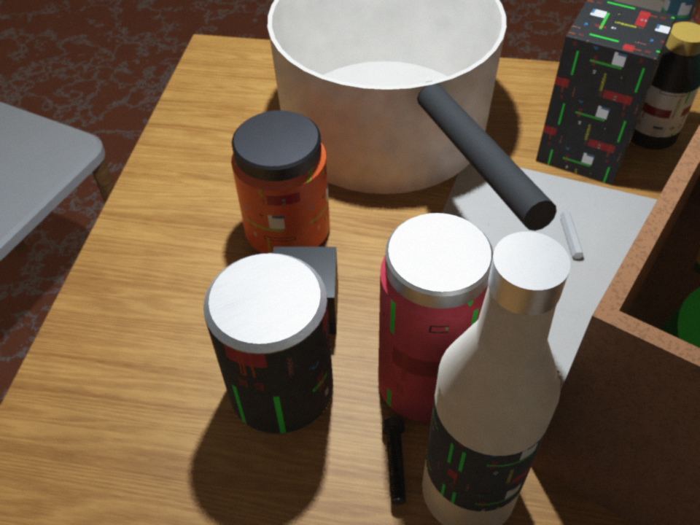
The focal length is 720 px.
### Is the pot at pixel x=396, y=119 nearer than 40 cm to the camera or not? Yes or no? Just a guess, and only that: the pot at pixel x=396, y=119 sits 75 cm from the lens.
No

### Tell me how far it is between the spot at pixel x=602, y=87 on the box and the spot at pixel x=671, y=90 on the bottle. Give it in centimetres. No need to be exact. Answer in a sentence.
A string stretched from the spot at pixel x=602, y=87 on the box to the spot at pixel x=671, y=90 on the bottle would measure 8 cm.

